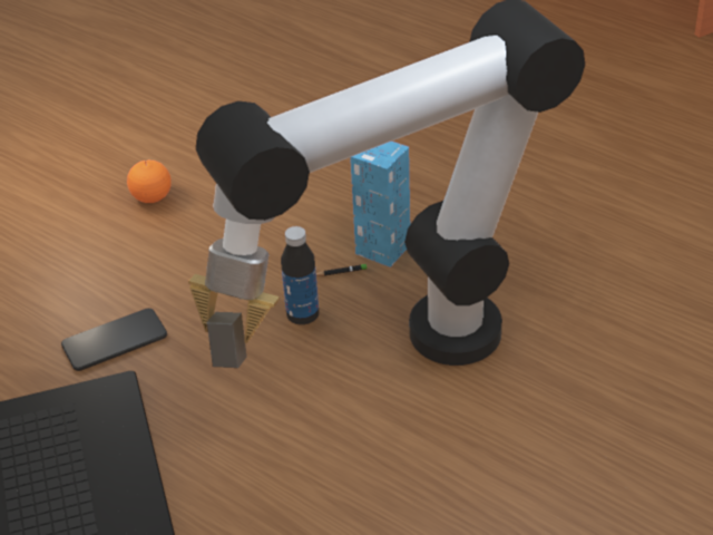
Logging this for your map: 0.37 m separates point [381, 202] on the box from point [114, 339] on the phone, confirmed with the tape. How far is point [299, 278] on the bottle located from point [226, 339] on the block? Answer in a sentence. I get 0.19 m.
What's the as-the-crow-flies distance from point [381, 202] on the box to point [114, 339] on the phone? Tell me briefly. 0.37 m
